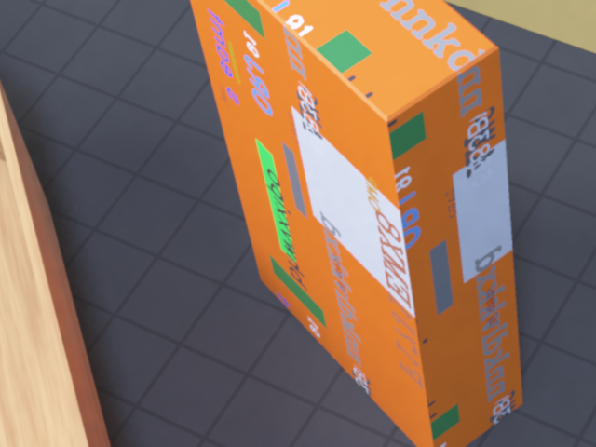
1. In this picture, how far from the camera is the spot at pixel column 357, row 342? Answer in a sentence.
I'd estimate 597 mm.
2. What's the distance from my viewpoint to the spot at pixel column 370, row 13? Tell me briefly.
Somewhere near 486 mm.
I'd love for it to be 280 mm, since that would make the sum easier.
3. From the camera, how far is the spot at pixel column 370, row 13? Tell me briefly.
486 mm.
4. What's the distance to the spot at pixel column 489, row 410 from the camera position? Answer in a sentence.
I'd say 600 mm.
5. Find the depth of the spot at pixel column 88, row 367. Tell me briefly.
636 mm.
